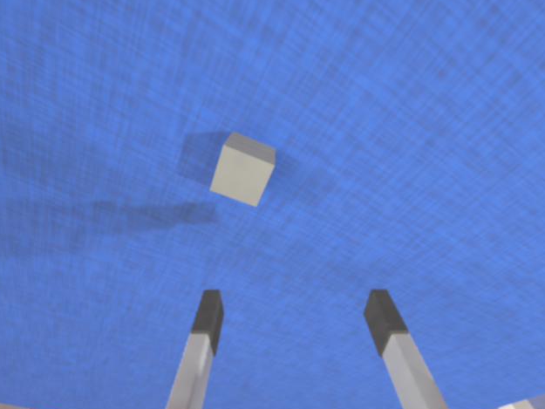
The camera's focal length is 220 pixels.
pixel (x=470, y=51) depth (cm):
14.3
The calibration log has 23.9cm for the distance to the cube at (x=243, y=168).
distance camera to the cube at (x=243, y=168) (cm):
23.9
